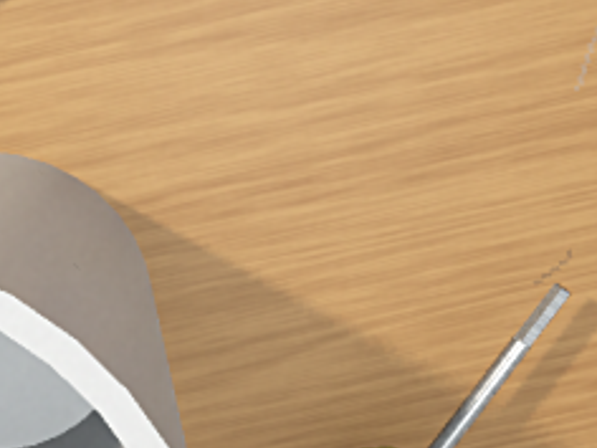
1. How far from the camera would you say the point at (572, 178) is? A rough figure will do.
About 0.17 m.
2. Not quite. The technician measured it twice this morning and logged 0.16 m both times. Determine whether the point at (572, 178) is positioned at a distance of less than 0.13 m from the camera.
No.
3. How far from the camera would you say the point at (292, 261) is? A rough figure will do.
About 0.16 m.
